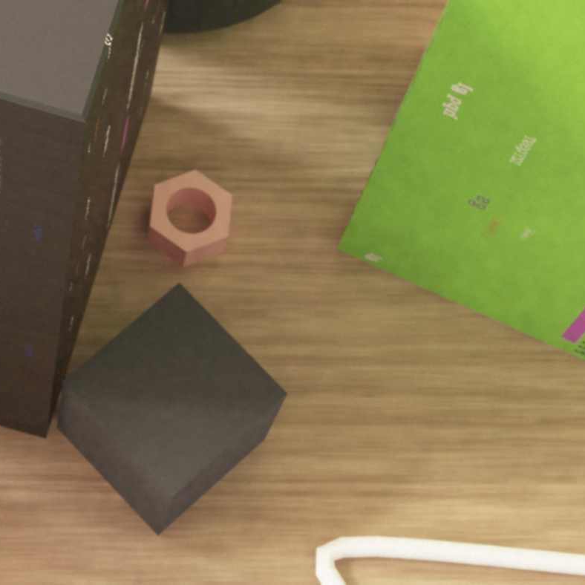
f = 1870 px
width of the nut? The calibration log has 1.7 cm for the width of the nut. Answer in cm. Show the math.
Physical size ≈ 1.7 cm (your figure)
No estimate is needed, so the answer is 1.7 cm.
